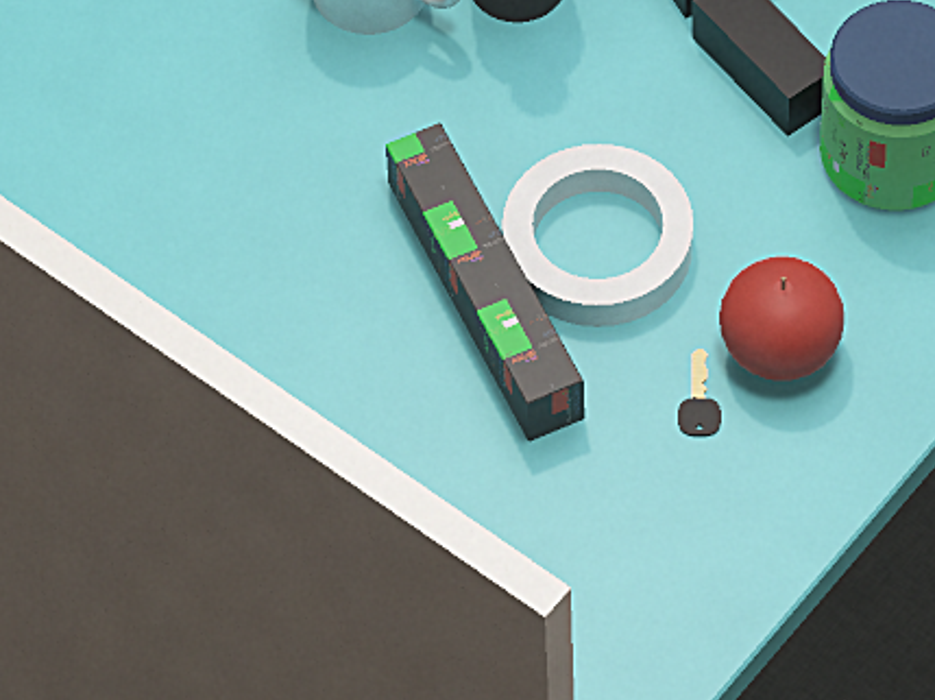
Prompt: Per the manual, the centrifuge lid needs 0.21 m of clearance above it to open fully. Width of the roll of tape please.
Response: 0.11 m

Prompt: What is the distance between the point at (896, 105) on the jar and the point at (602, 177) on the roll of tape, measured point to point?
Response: 0.19 m

